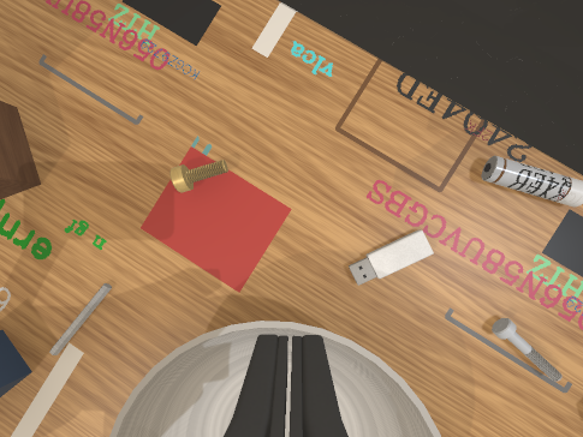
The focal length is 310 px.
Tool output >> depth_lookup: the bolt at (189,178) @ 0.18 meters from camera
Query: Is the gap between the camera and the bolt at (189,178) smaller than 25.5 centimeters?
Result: yes
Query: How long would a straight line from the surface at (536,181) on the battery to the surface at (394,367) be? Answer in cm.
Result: 12.7
